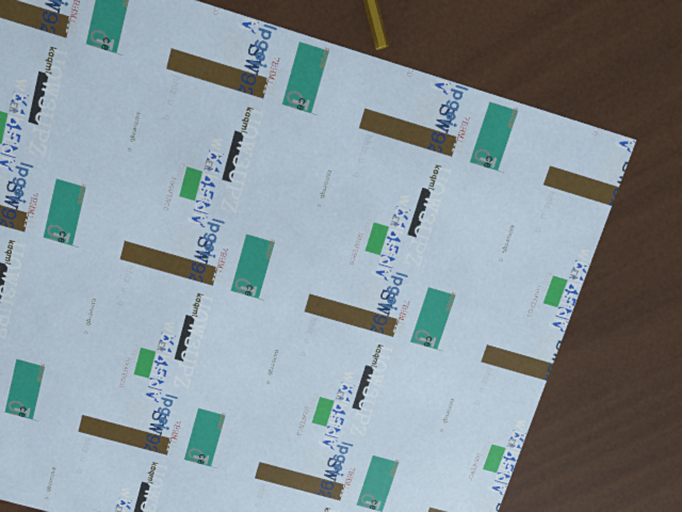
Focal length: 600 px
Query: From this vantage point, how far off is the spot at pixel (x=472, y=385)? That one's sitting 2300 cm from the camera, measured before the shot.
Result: Roughly 24.2 cm. The 2300 cm figure must have the wrong number or unit.
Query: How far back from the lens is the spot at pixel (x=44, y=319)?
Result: 23.4 cm.
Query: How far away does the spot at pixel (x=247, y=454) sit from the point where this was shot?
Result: 24.5 cm.
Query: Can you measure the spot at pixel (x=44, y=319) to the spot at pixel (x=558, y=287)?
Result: 20.1 cm.
